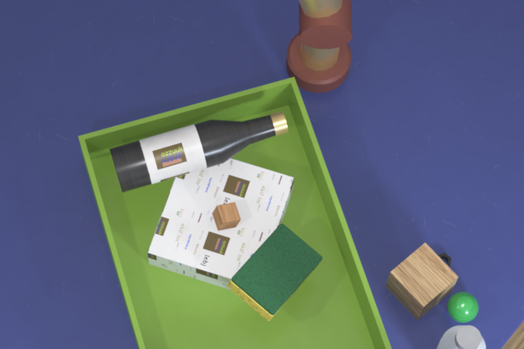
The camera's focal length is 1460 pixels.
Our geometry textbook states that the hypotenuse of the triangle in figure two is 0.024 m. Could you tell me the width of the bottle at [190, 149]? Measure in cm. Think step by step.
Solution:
Depth ≈ 189.3 cm
Edge pixels: (194, 124), (207, 167)
Size in the image = √((207 - 194)² + (167 - 124)²) = 45 px
Actual size = depth · size in the image / focal length = 189.3 · 45 / 1460 = 5.8 cm
